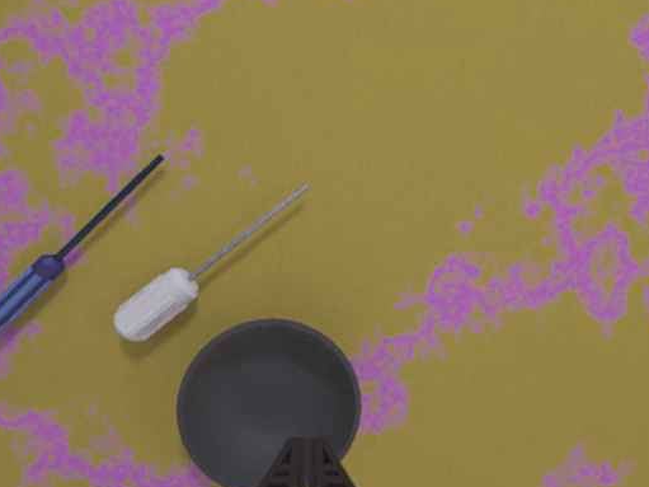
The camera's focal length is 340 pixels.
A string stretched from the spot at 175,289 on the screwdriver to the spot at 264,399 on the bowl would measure 8.4 cm.
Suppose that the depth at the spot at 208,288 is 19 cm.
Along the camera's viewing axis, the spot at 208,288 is 19 cm out.
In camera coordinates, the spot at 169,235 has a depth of 18.7 cm.
